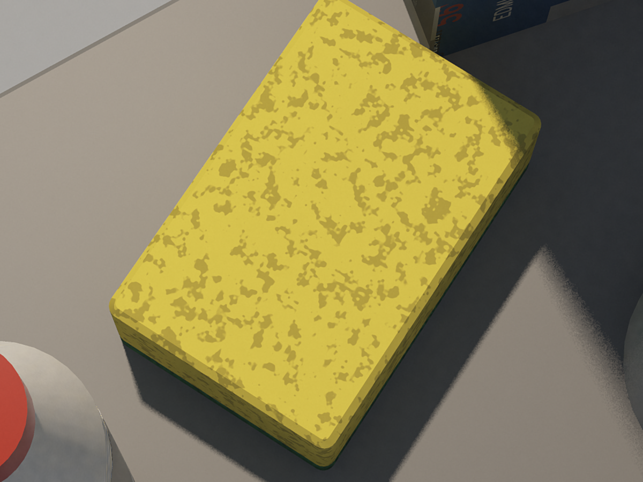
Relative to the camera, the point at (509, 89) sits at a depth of 25 in.
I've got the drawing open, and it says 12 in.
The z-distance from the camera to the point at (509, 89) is 12 in.
